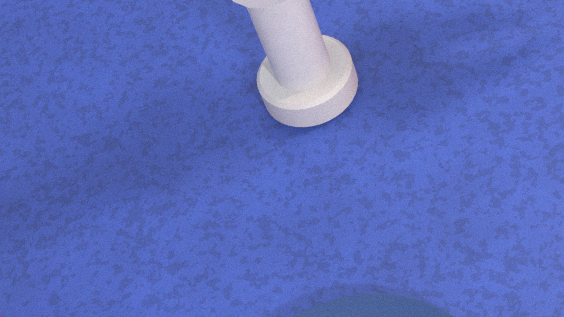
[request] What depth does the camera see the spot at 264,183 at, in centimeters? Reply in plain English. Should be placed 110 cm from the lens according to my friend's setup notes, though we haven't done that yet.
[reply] Around 125.6 cm.
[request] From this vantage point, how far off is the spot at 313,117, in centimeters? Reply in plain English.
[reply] I'd estimate 126.7 cm.
